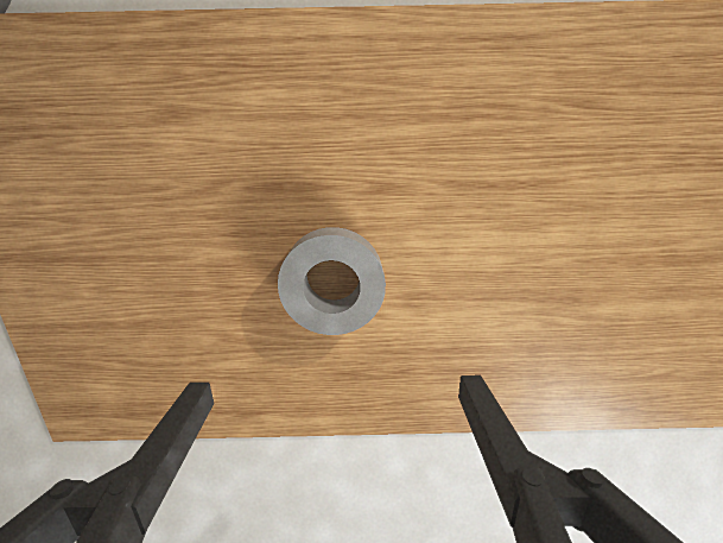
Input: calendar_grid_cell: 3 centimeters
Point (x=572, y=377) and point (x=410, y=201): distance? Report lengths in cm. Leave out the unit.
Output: 16.8
